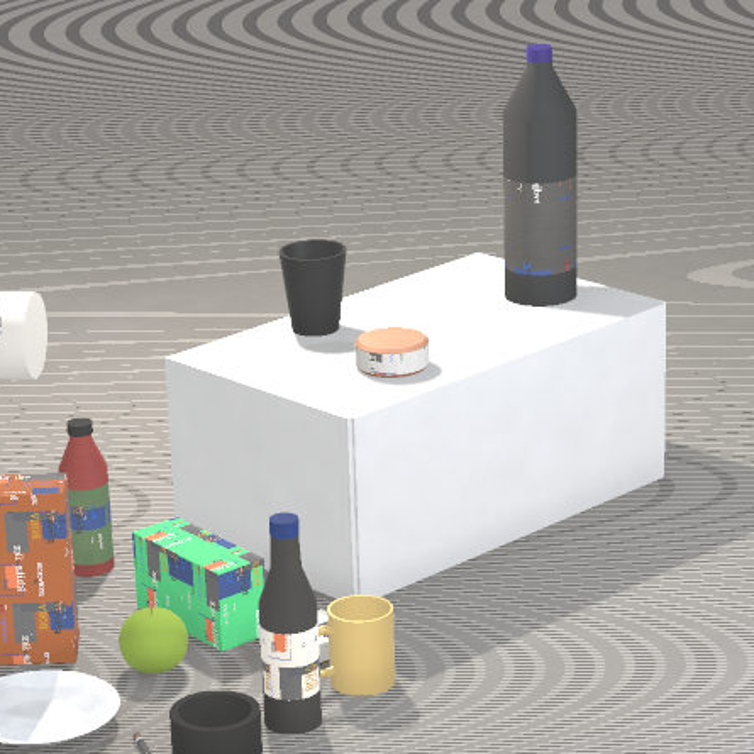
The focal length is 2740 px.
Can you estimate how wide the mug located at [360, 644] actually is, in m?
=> The span of the mug located at [360, 644] from edge to edge is 0.07 metres.
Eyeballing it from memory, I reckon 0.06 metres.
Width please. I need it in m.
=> Width-wise, the mug located at [360, 644] comes in at 0.07 metres.
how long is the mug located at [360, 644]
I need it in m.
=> The overall length of the mug located at [360, 644] works out to 0.11 metres.
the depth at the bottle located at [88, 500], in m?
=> The bottle located at [88, 500] sits 3.21 metres from the camera.
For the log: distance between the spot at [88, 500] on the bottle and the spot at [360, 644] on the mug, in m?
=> The Euclidean distance from the spot at [88, 500] on the bottle to the spot at [360, 644] on the mug measures 0.46 metres.
